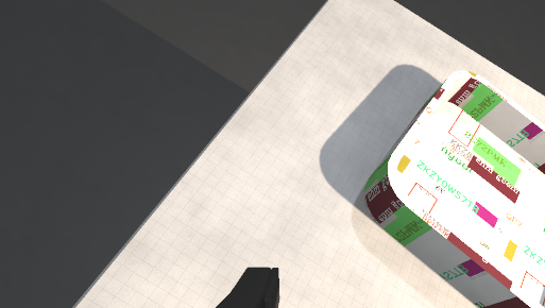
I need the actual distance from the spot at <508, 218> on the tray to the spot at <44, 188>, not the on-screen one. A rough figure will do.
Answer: Approx. 104 centimetres
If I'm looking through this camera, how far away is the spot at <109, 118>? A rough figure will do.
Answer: Approx. 122 centimetres
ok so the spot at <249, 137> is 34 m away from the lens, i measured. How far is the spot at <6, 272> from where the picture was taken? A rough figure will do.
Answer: Approx. 98 centimetres
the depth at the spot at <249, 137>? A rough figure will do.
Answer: 34 m can't be right. It looks like about 34 centimetres.
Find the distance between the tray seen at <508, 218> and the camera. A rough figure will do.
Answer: Approx. 36 centimetres
